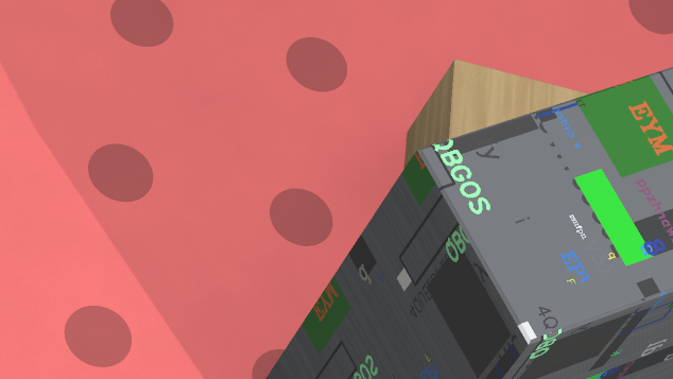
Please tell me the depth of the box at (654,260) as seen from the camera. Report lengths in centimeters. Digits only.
86.4
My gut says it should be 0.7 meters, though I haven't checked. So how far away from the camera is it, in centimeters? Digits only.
86.4
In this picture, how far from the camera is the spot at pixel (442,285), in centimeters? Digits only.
86.7
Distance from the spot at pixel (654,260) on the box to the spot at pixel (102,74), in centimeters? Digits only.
22.2
